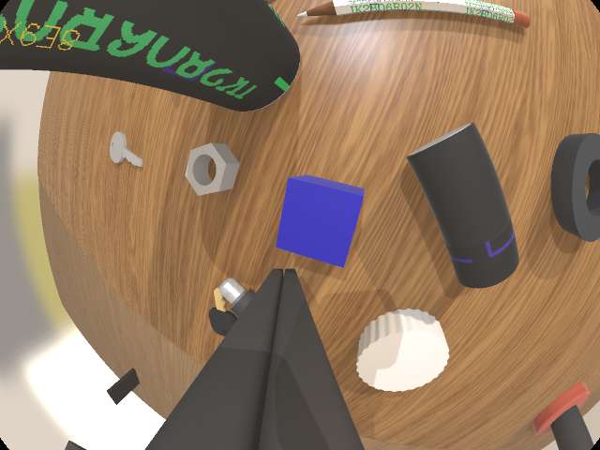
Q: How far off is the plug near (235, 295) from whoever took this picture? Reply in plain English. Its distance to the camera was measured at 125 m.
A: That 125 m doesn't fit this picture. I'd estimate 125 millimeters.
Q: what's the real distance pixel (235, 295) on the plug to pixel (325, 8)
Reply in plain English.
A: About 163 millimeters, straight-line.
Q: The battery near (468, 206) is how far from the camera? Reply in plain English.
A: That's 64 millimeters.
